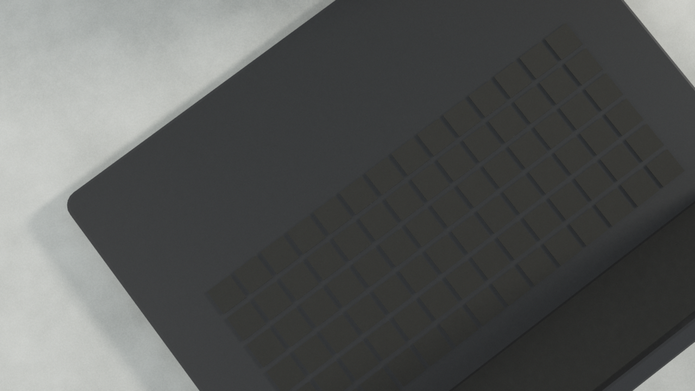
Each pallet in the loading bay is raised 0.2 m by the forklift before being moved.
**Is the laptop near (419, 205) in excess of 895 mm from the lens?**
No.

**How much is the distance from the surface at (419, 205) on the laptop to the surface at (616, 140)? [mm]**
122 mm.

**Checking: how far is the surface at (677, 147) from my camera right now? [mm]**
780 mm.

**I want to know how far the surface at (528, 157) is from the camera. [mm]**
778 mm.

